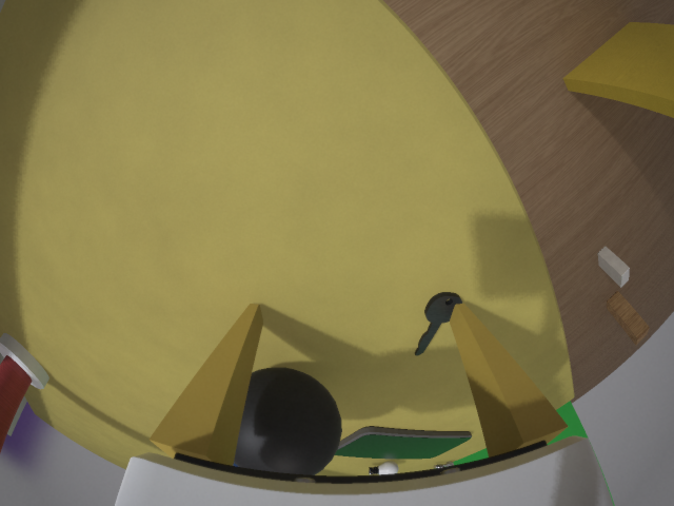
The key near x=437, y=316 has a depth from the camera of 12.9 cm.
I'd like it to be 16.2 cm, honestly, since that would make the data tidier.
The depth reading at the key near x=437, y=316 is 12.9 cm.
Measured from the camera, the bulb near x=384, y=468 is 26.6 cm away.
